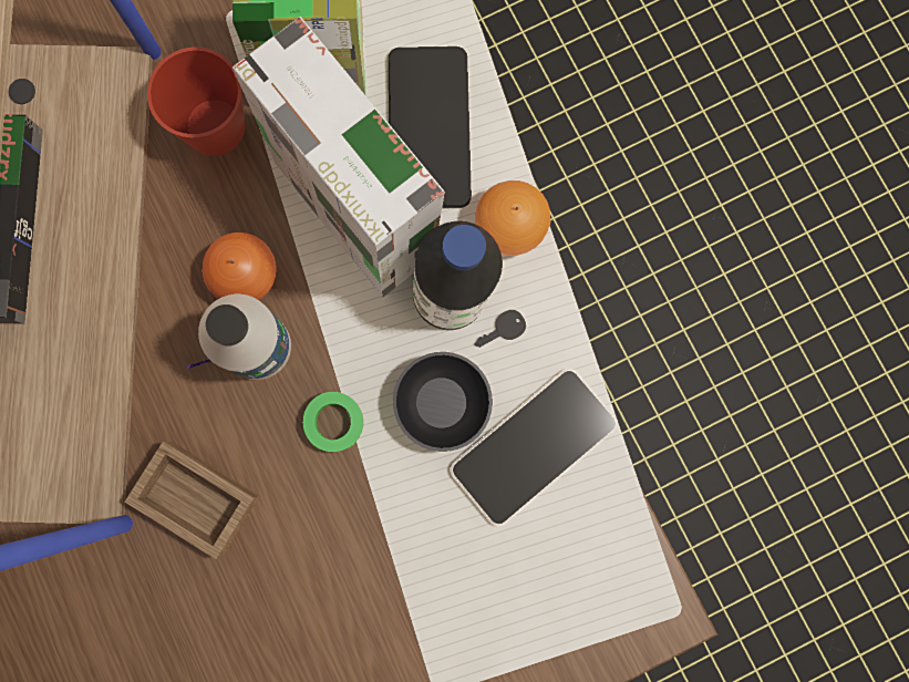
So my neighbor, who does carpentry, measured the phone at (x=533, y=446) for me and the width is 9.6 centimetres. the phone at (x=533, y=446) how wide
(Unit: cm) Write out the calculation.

Real size ≈ 9.6 cm (as stated)
No estimate is needed, so the answer is 9.6 cm.
